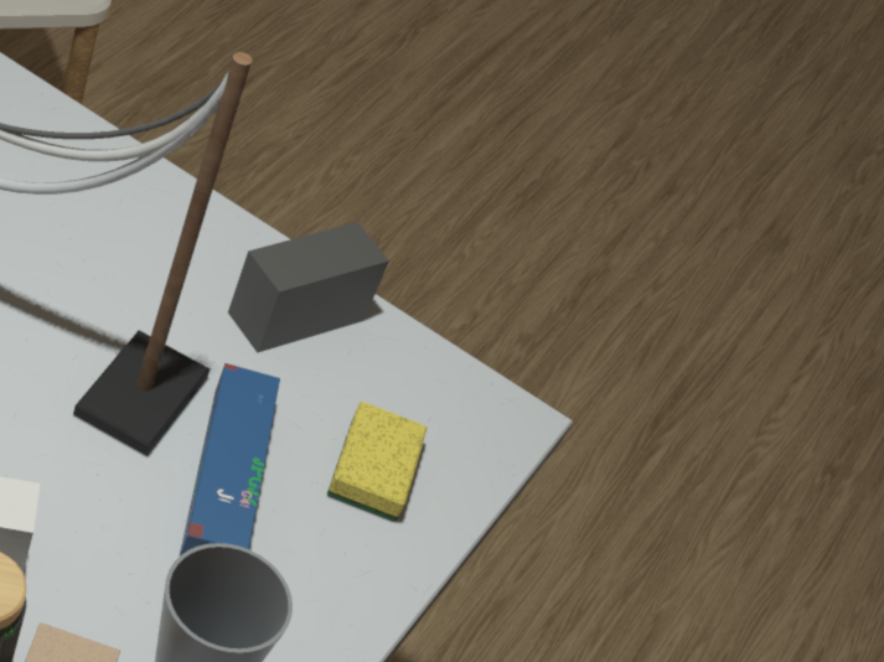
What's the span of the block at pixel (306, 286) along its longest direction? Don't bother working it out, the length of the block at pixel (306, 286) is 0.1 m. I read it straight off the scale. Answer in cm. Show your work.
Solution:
Real size = 10.0 cm, as given
So the length is 10.0 cm.
